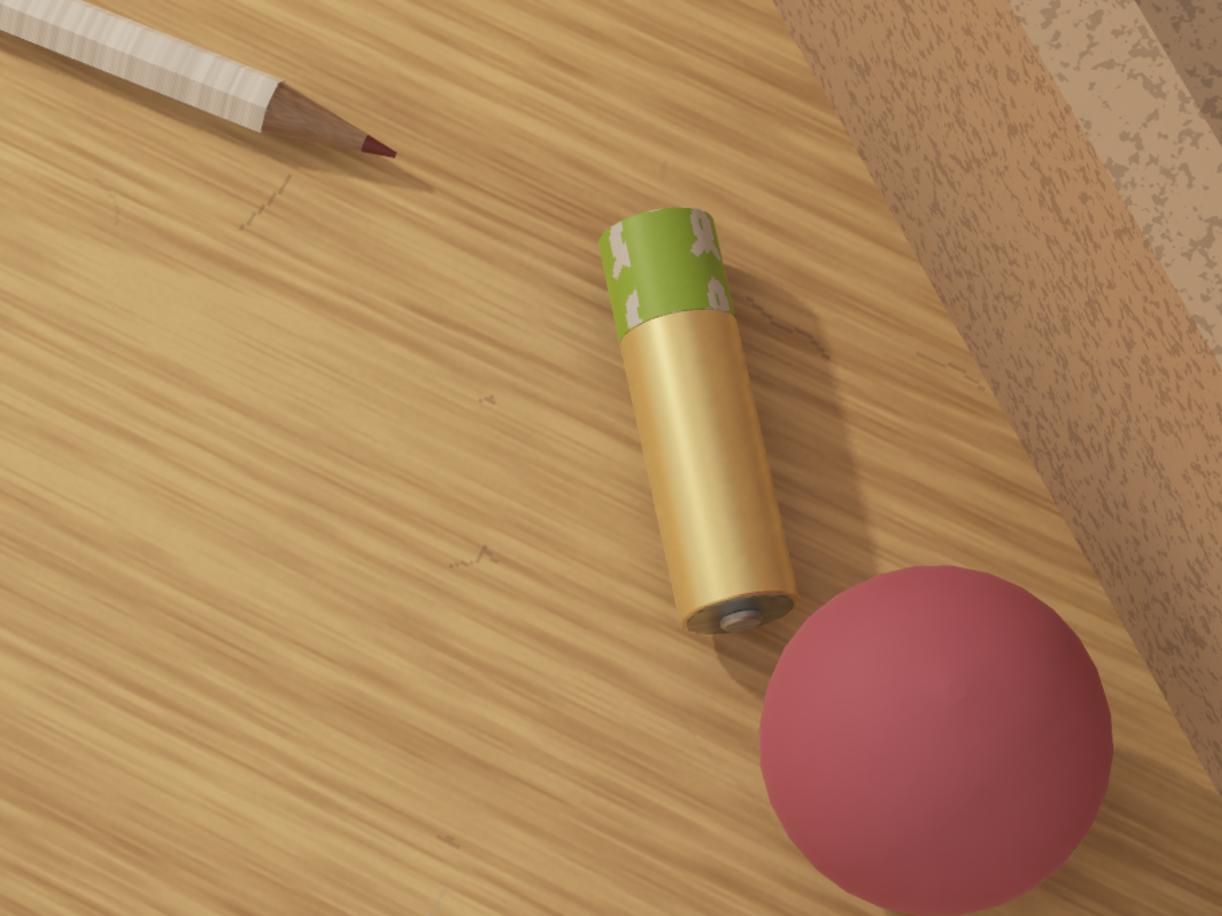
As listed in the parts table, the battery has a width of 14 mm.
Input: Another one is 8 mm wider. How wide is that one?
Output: 22 mm
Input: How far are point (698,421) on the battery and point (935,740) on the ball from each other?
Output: 57 mm
